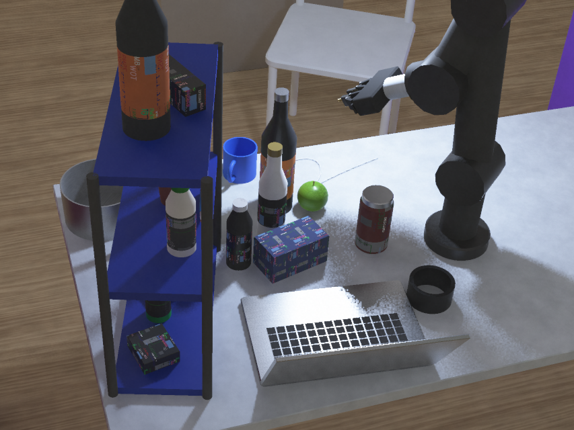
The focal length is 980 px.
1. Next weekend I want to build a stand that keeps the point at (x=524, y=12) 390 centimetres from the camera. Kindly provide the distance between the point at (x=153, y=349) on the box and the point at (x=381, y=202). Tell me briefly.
roughly 56 centimetres
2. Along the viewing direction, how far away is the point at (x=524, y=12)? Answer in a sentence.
I'd say 444 centimetres.
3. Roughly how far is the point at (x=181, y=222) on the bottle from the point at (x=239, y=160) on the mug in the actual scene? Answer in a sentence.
I'd say 61 centimetres.
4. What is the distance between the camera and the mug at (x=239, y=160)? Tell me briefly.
Somewhere near 222 centimetres.
